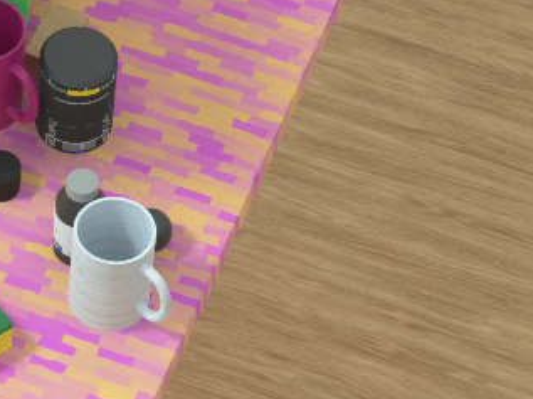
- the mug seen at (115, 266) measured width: 0.08 metres.
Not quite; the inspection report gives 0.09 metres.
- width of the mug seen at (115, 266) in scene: 0.09 metres.
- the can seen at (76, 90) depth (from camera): 4.38 metres.
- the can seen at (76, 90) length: 0.14 metres.
